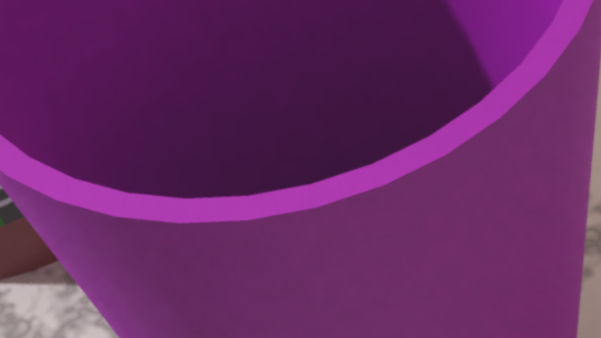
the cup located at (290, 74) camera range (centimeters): 23.7
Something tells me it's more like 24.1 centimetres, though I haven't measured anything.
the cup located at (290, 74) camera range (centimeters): 23.7
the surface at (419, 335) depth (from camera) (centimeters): 17.8
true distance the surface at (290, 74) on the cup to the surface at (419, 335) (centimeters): 6.9
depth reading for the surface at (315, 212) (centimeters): 15.2
